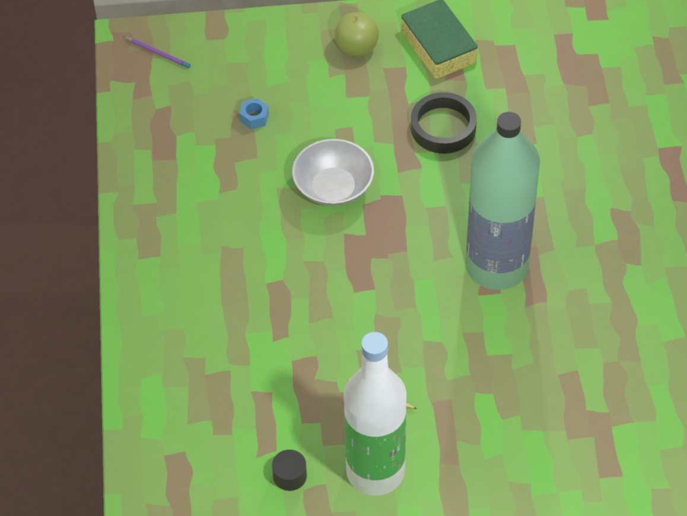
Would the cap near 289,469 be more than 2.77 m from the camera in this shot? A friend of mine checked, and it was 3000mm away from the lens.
yep
